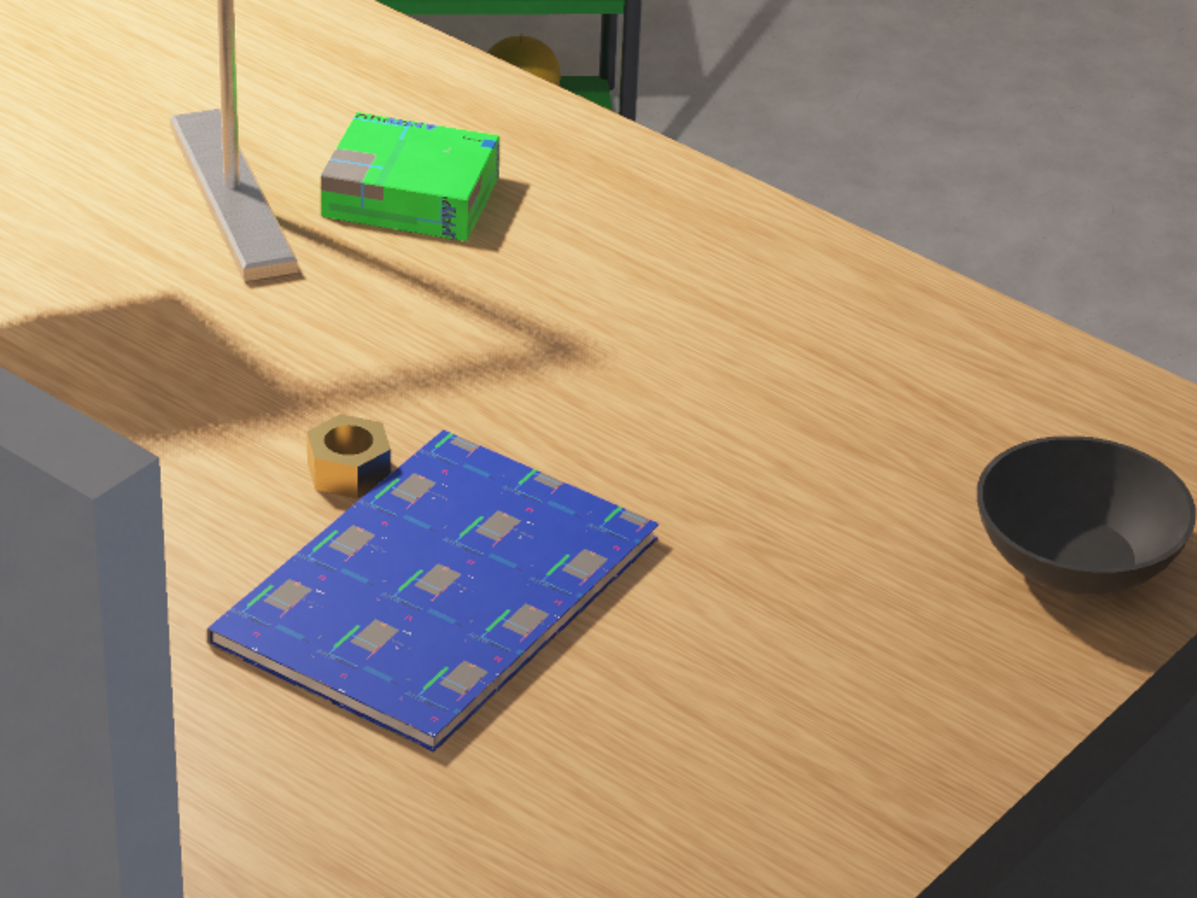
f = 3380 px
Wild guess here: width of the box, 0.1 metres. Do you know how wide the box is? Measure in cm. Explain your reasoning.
Depth ≈ 187.5 cm
Opposite edges: (329, 162), (491, 189)
Size in pixels = √((491 - 329)² + (189 - 162)²) = 164 px
Physical size = depth · size in pixels / focal length = 187.5 · 164 / 3380 = 9.1 cm
